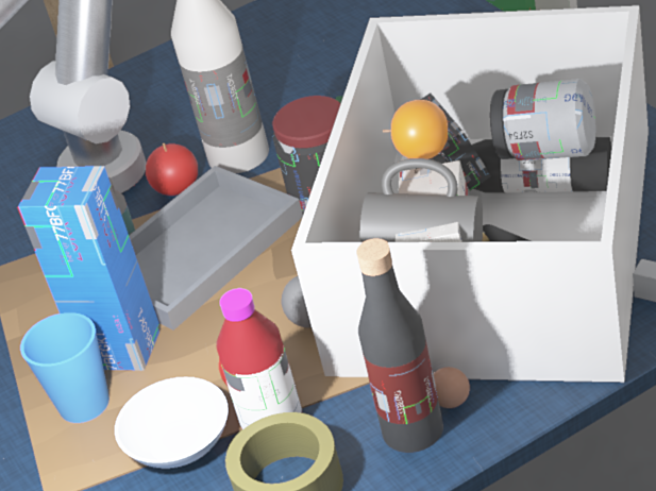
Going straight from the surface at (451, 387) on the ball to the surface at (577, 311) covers 0.5 feet.
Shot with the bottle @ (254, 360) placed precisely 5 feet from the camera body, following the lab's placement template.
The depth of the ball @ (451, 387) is 5.2 feet.
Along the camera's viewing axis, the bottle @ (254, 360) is 5 feet out.
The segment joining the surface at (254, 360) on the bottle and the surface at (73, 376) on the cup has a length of 0.7 feet.
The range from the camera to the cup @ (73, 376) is 5.3 feet.
